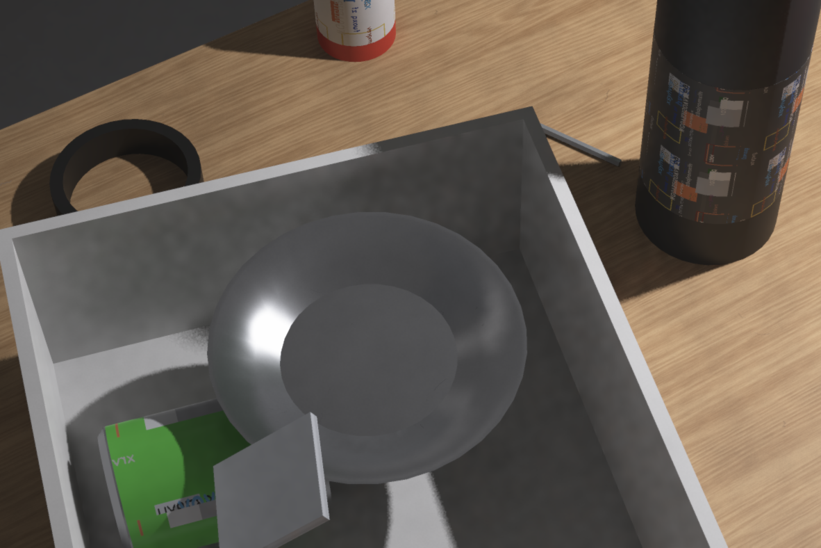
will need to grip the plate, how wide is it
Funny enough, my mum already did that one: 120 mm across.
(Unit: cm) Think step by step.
Actual span = 12.0 cm (as stated)
So the width is 12.0 cm.
